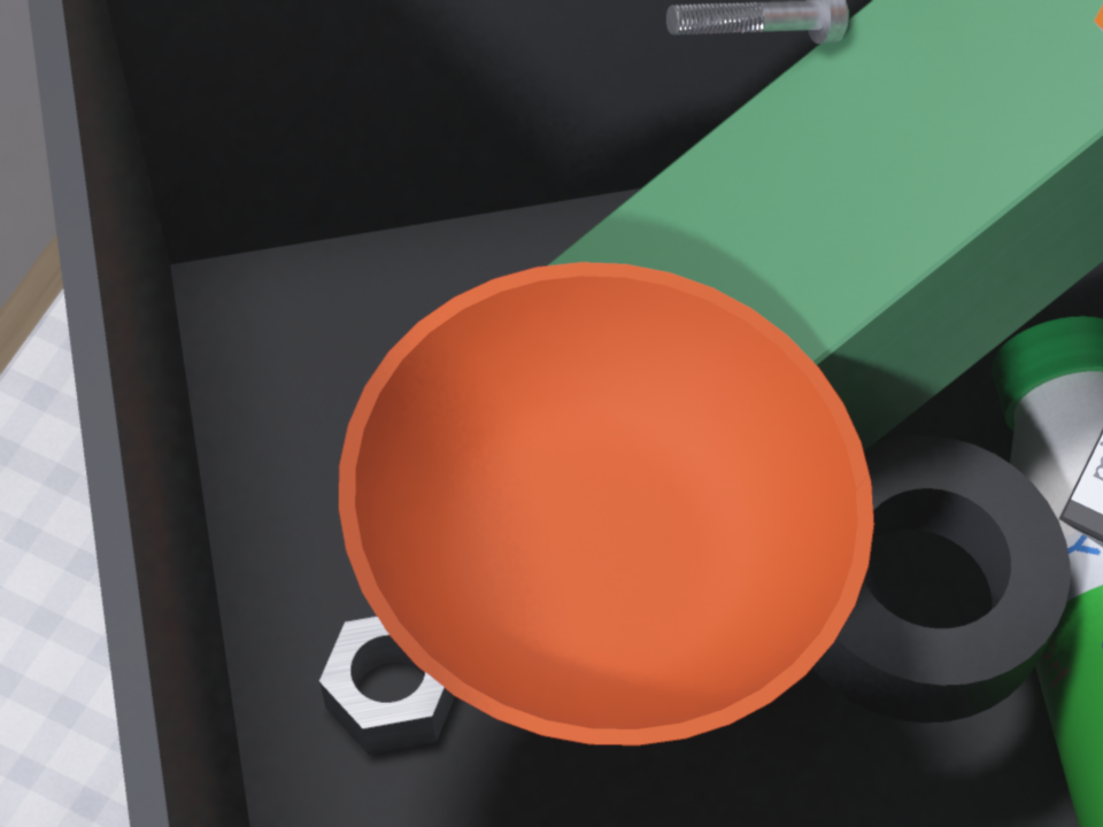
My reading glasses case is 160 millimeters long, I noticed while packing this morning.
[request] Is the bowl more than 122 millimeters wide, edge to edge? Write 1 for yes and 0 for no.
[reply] 0
